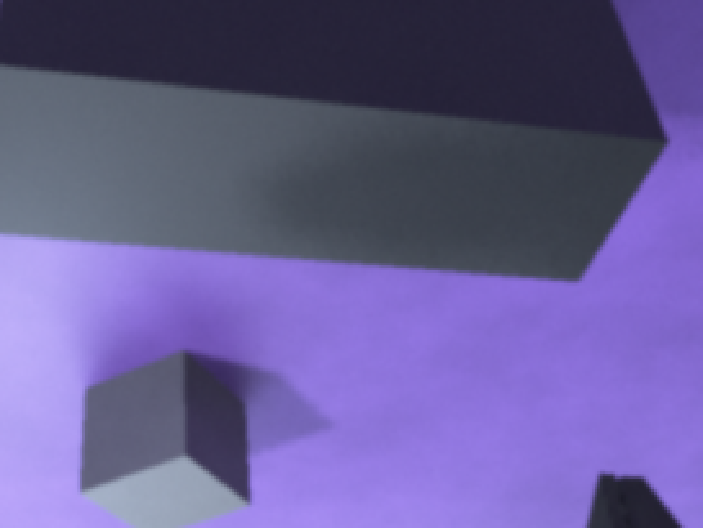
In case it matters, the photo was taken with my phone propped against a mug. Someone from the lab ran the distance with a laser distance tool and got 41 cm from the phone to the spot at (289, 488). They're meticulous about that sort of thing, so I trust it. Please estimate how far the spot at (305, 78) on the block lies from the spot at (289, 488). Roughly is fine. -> Approximately 25 cm.
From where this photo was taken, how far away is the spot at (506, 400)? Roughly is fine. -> Approximately 38 cm.
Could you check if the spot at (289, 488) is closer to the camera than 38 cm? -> No.
